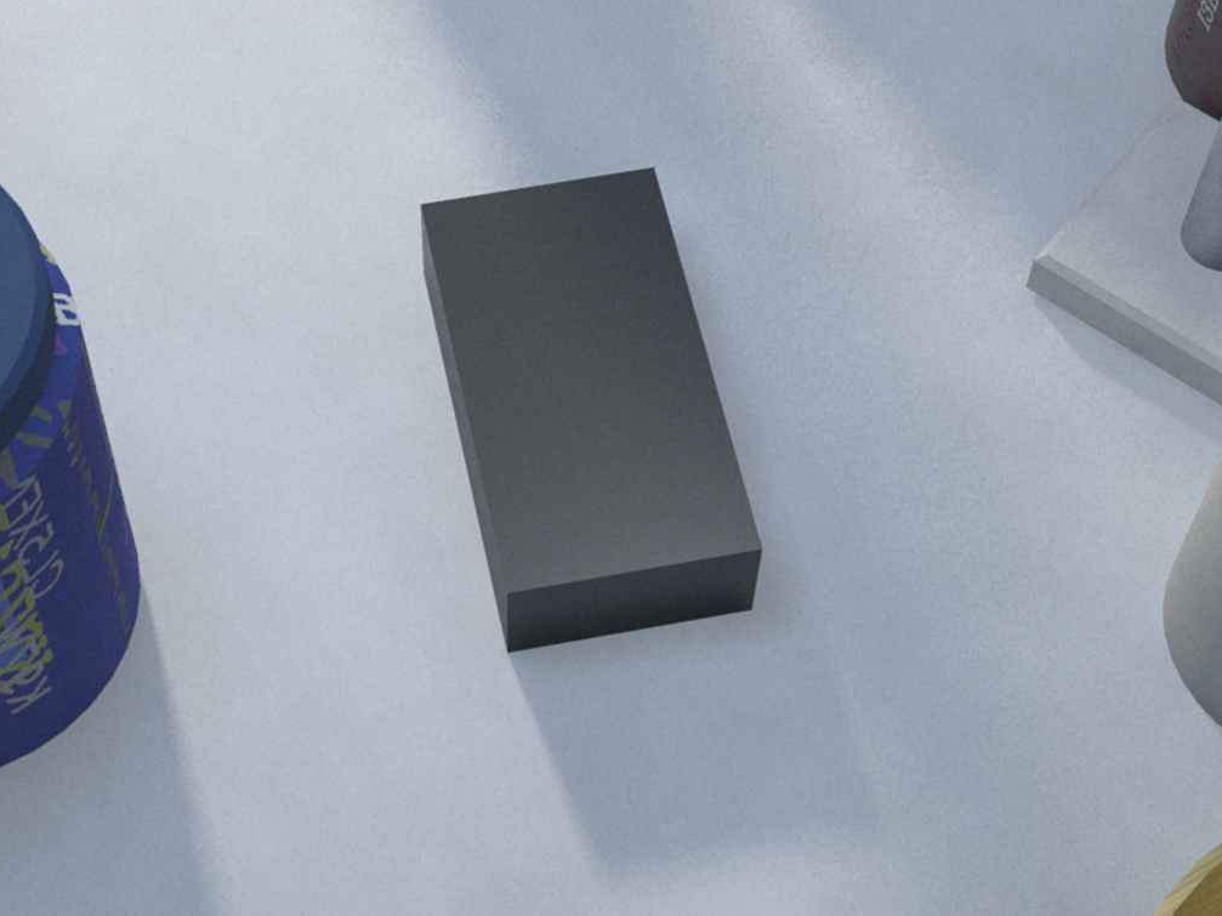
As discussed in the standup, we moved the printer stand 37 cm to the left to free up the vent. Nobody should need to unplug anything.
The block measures 6 cm across.
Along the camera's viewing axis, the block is 57 cm out.
